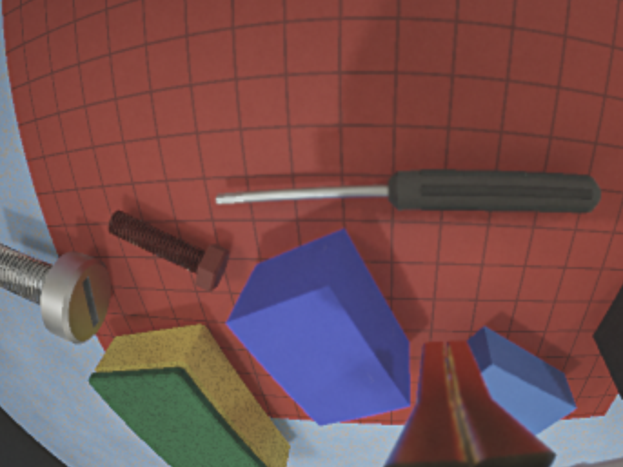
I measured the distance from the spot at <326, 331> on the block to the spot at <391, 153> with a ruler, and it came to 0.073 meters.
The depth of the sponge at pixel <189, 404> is 0.195 meters.
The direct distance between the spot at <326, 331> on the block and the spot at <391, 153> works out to 0.073 meters.
